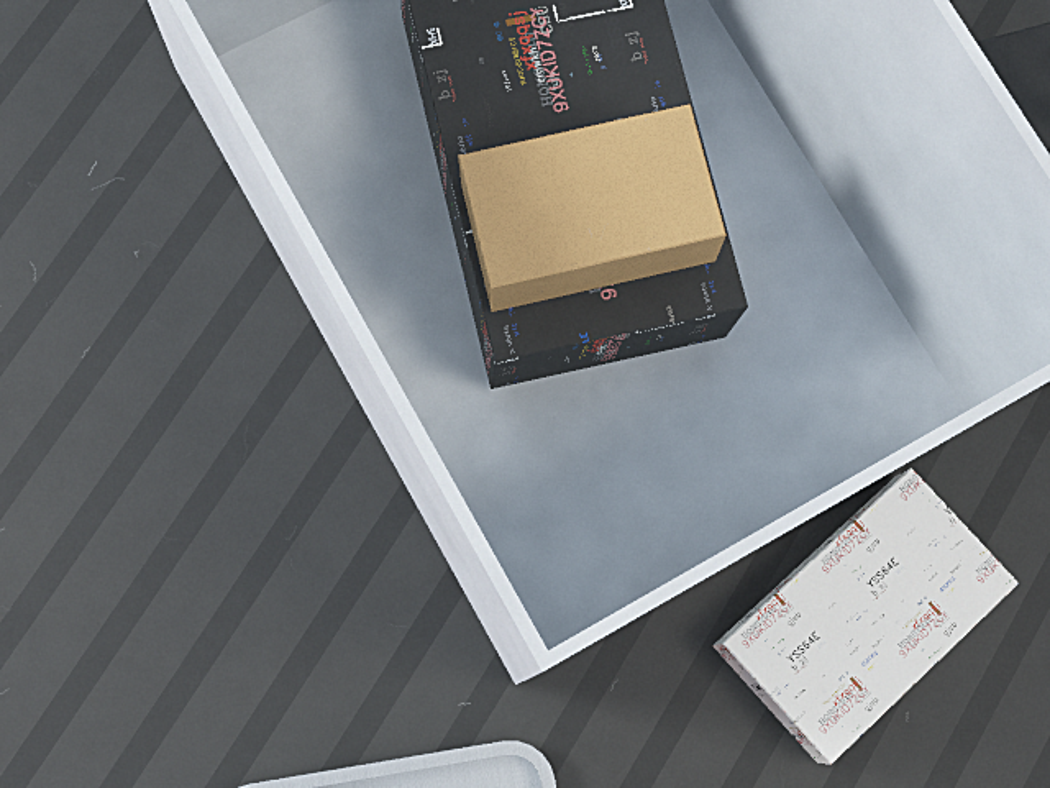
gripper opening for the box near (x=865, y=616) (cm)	8.4
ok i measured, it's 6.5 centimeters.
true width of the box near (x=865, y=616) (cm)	6.5
